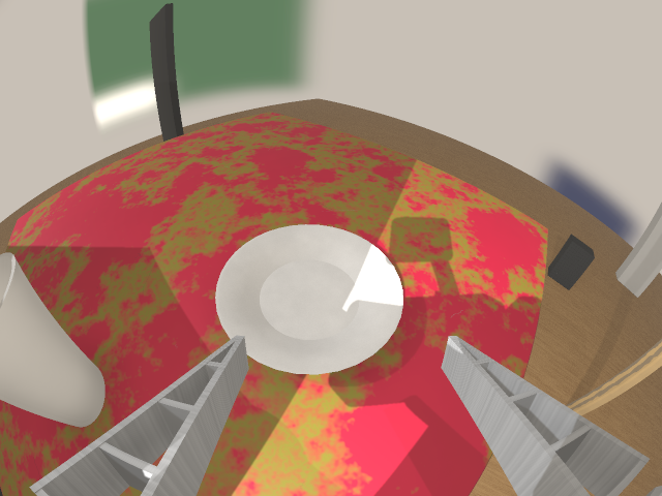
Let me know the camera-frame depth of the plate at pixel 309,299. 7.8 inches
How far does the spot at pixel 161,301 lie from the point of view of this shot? 7.3 inches
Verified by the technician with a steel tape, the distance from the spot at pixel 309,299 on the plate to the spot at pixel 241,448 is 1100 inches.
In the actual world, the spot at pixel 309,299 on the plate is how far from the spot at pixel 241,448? About 4.8 inches, going by the photo. Is 1100 inches a typo?
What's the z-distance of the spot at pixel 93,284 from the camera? 7.2 inches
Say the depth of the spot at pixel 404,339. 7.1 inches
